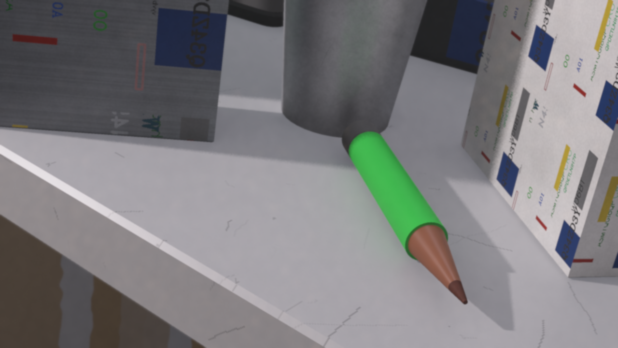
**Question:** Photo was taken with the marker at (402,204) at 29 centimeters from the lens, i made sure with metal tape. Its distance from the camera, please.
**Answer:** 29 centimeters.

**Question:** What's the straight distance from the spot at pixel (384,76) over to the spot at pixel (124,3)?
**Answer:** 10 centimeters.

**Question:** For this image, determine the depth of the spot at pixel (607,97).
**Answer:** 27 centimeters.

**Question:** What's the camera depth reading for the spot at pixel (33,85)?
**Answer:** 32 centimeters.

